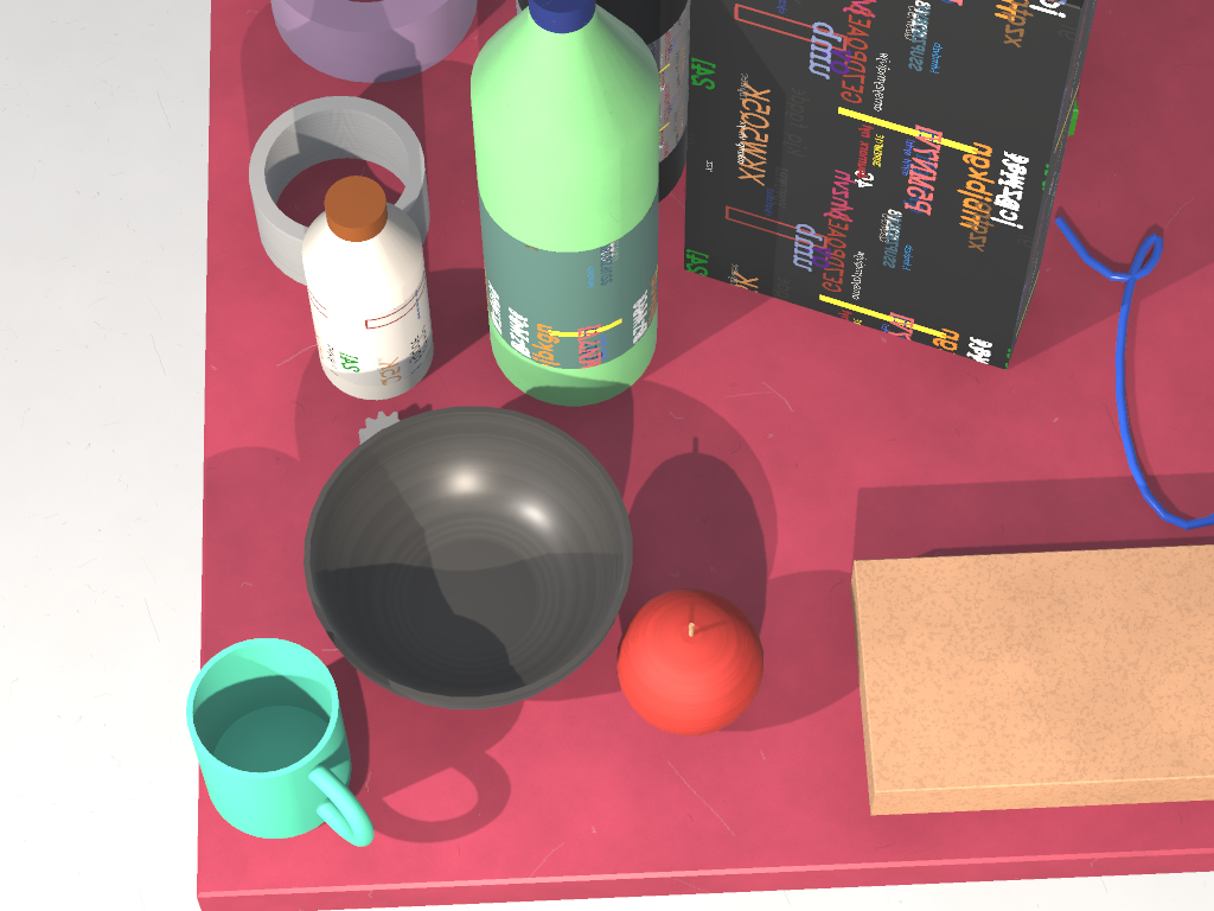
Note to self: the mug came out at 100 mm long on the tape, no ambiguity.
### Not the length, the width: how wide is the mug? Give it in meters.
0.07 metres

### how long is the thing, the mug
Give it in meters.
0.1 metres

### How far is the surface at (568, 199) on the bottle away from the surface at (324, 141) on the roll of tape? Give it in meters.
0.27 metres

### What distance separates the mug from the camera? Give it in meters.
1.58 metres

